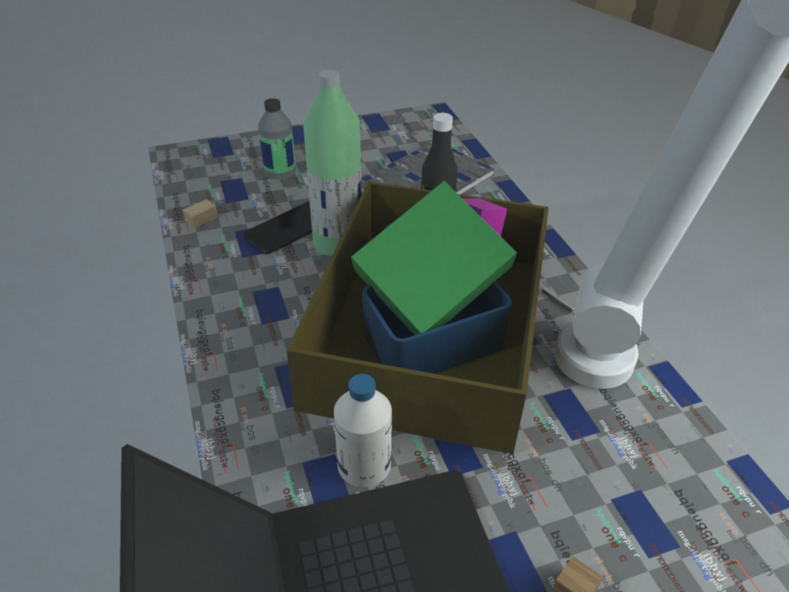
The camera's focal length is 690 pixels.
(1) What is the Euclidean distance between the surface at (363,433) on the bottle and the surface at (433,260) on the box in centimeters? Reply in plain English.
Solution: 29.2 centimetres or so.
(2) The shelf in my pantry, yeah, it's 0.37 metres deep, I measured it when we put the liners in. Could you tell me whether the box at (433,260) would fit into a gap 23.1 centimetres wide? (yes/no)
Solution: yes
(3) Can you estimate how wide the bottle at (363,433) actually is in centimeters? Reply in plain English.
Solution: Around 6.4 centimetres across.
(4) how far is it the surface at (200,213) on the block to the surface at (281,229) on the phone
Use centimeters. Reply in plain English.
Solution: Around 14.9 centimetres, point to point.
